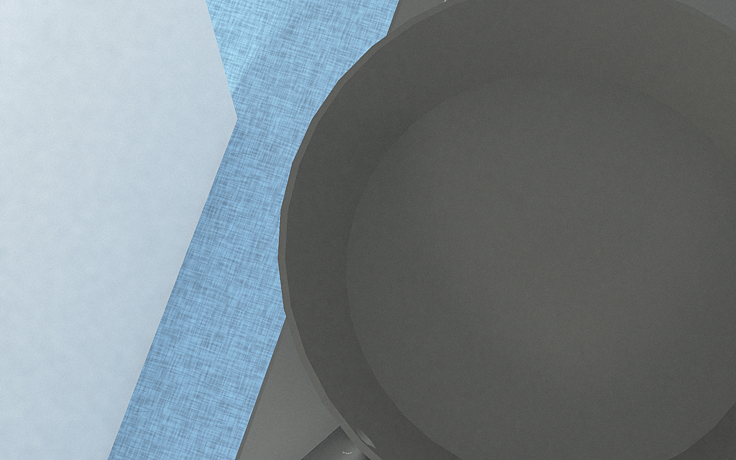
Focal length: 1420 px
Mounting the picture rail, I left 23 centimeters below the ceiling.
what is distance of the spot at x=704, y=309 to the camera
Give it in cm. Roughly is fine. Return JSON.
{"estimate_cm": 61}

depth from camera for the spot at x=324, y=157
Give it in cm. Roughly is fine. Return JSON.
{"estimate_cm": 60}

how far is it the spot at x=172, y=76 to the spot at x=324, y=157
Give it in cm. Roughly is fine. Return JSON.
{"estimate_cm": 59}

